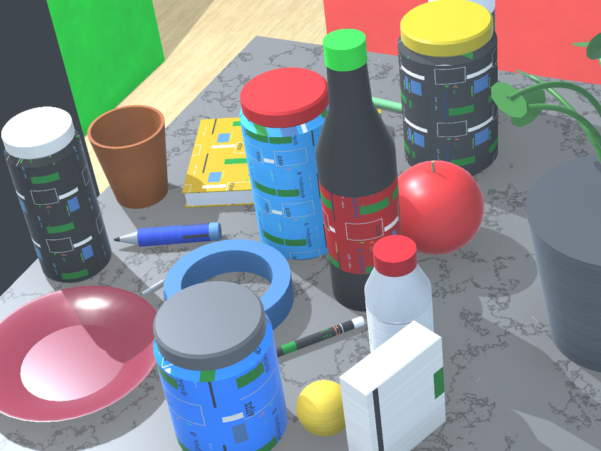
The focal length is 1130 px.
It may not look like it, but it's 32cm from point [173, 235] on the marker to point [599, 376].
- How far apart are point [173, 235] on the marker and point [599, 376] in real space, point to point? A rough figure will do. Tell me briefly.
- It comes to 32cm.
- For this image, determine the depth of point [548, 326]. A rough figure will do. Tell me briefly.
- 73cm.
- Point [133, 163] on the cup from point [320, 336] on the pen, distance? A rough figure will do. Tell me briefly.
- Straight line: 21cm.
